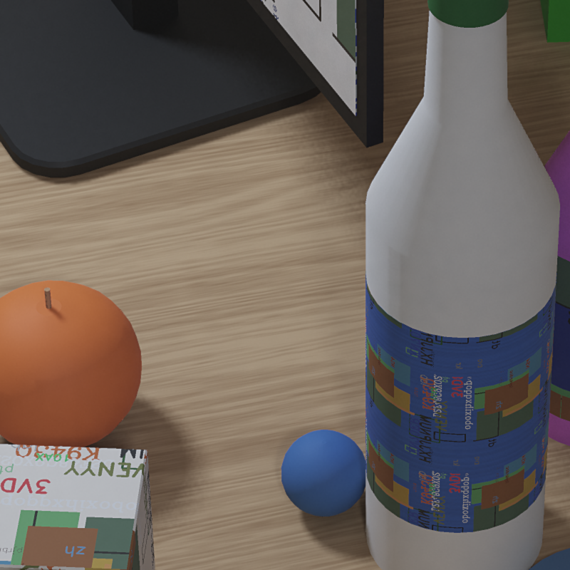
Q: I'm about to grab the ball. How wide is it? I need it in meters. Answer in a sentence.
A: In reality, the ball is 0.04 m wide.
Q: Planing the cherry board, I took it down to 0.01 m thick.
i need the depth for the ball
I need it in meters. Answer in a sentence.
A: Measured from the camera, the ball is 1.35 m away.
